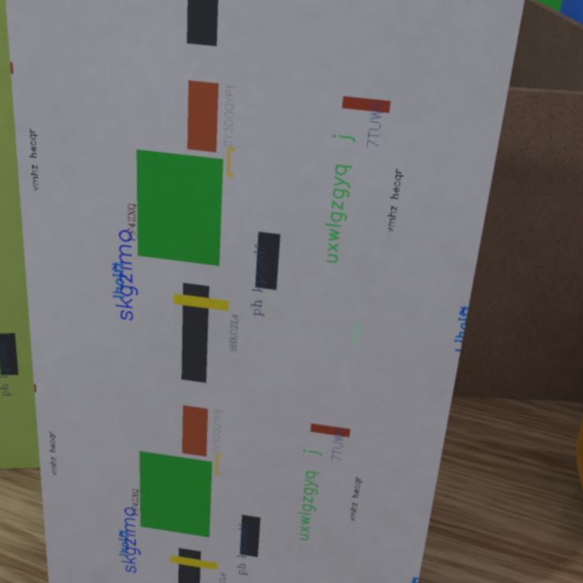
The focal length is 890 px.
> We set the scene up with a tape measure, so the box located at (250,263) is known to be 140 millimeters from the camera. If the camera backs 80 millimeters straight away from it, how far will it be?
220 millimeters
